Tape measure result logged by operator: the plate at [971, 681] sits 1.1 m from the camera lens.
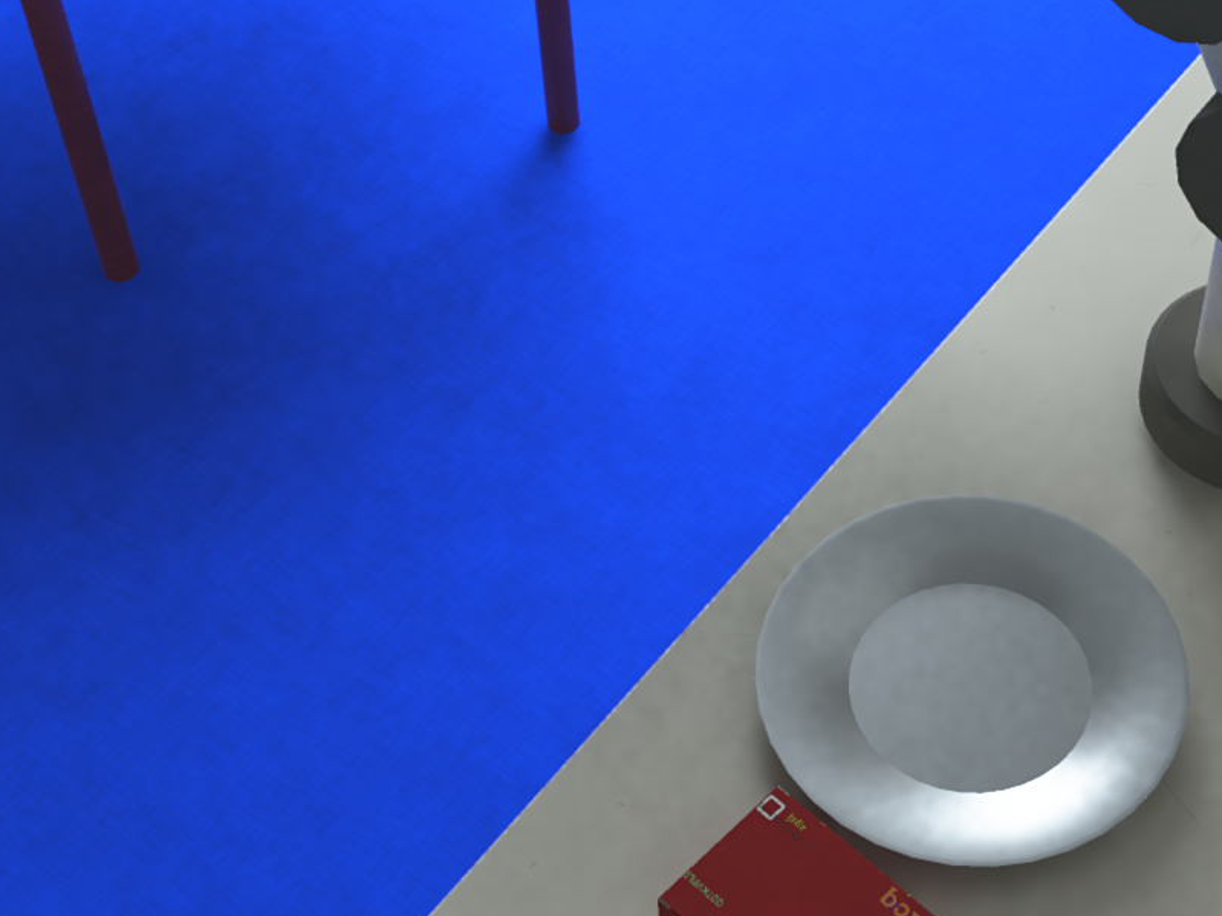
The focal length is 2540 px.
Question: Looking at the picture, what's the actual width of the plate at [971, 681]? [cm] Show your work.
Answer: Distance from the camera ≈ 110.0 cm (given)
Opposite edges: (755, 670), (1189, 690)
Size in pixels = √((1189 − 755)² + (690 − 670)²) = 434 px
True size = distance from the camera × size in pixels / focal length = 110.0 × 434 / 2540 = 18.8 cm
